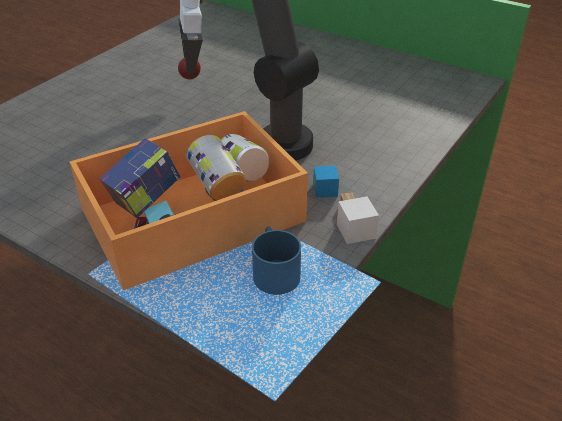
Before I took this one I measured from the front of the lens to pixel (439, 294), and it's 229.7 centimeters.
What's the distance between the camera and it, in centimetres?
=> 229.7 centimeters
